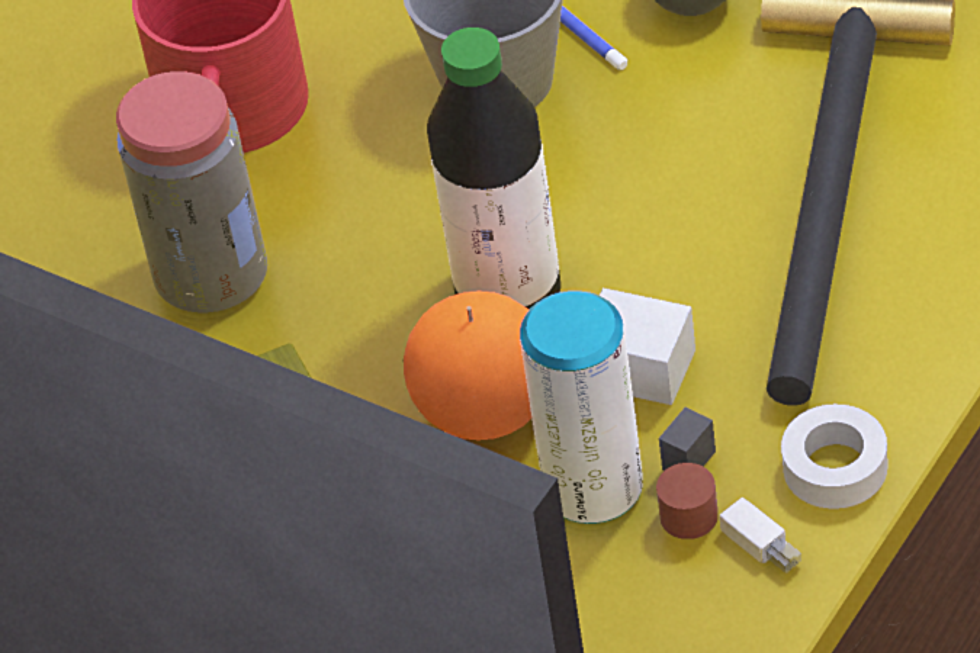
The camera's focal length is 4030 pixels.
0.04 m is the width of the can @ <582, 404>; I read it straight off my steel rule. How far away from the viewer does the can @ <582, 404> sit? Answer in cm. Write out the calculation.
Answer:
Real size ≈ 4.0 cm, as given
Edges: (532, 414), (632, 400)
Size in the image = sqrt((632 - 532)^2 + (414 - 400)^2) = 101 px
Depth = focal length * real size / size in the image = 4030 * 4.0 / 101 = 159.6 cm
